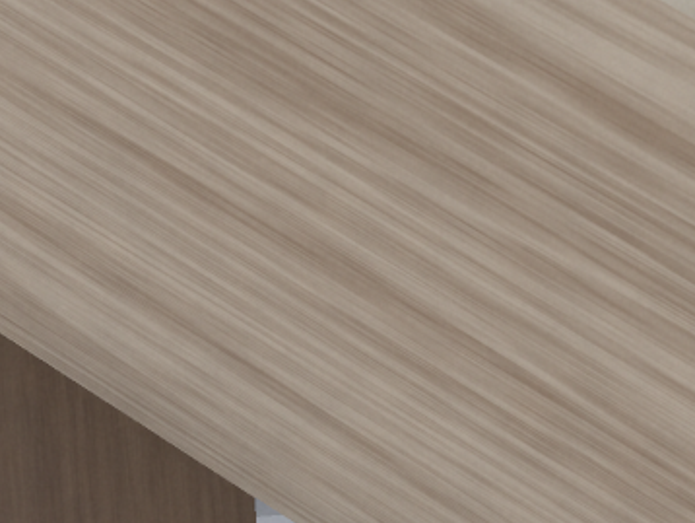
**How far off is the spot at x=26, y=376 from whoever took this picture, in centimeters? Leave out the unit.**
93

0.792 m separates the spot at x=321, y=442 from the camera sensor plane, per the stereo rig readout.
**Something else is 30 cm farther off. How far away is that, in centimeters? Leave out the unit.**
109.2

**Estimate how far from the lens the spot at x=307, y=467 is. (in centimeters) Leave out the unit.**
82.5

